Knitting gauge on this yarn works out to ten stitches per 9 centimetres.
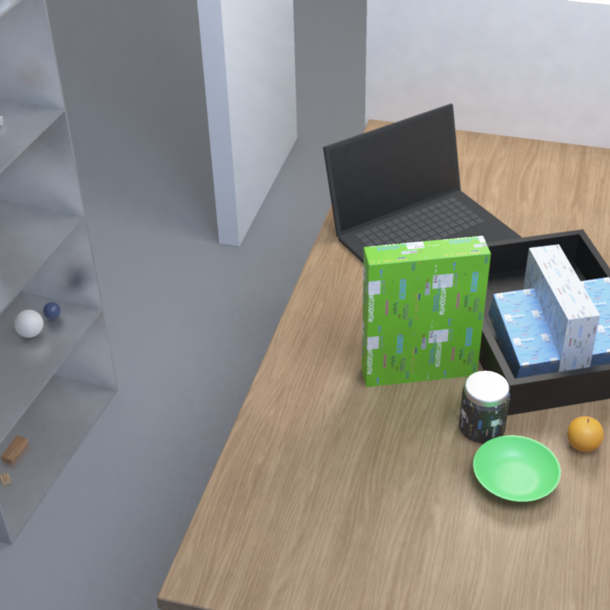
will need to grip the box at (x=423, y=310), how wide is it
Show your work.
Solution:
Distance ~ 182.8 cm
Endpoints: (362, 311), (483, 311)
Apparent size = 483 - 362 = 121 px
Focal length ~ 1060 px
Real size = distance * apparent size / focal length = 182.8 * 121 / 1060 = 20.9 cm
